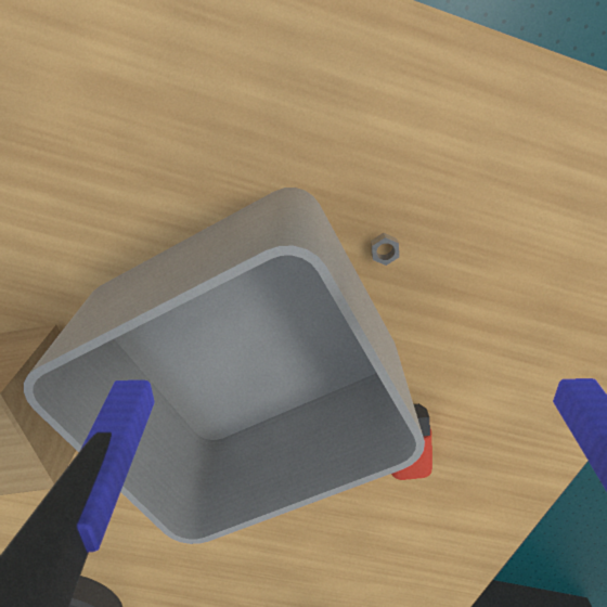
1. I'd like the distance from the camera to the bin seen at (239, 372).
28 cm
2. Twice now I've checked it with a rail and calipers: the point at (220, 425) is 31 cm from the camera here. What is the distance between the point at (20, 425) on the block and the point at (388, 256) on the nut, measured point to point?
19.5 cm
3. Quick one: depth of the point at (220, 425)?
31 cm
